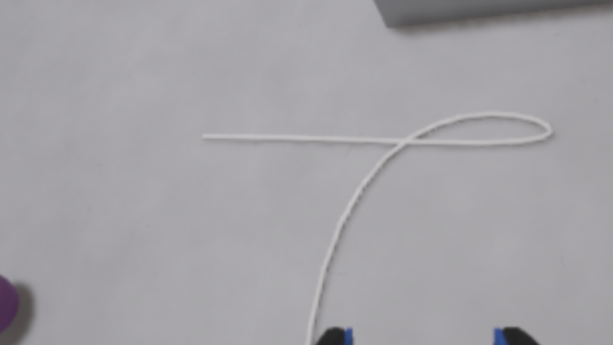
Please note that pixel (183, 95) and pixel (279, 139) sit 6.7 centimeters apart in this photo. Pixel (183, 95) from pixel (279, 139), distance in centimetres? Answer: 6.7 centimeters
